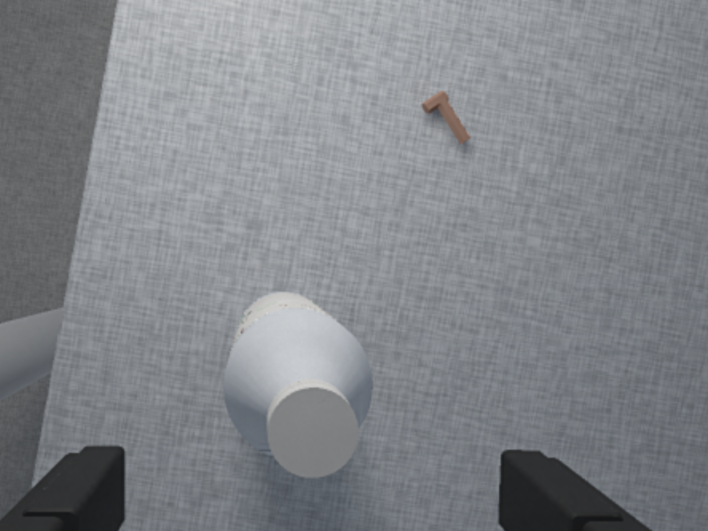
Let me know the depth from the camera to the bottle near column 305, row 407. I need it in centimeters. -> It's 18 cm away.
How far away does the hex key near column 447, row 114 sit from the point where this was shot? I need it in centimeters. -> It's about 40.2 cm away.
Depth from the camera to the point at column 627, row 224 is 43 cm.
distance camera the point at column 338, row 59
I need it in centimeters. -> 39.2 cm from the camera.
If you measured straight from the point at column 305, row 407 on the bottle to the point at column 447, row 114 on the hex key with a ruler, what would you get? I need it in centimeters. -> 27.7 cm
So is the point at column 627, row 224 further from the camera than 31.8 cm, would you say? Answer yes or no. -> yes
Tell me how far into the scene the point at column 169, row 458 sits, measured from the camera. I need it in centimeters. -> 37.4 cm from the camera.
